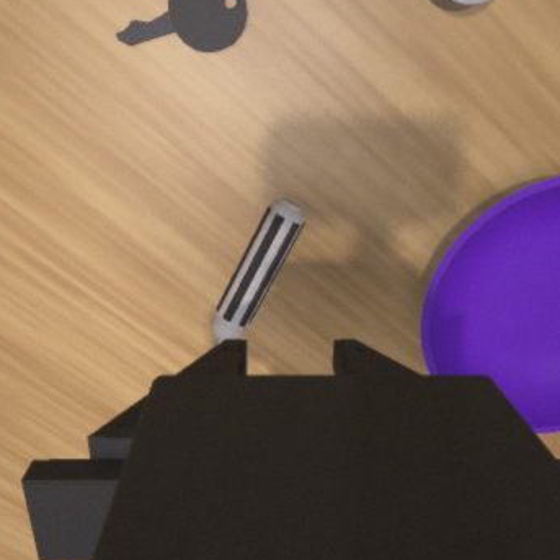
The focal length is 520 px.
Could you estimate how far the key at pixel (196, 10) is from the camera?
172 millimetres
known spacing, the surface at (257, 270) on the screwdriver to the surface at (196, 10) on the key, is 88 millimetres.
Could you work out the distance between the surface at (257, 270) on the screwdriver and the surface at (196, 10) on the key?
88 millimetres
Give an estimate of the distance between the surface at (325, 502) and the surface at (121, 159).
166 millimetres
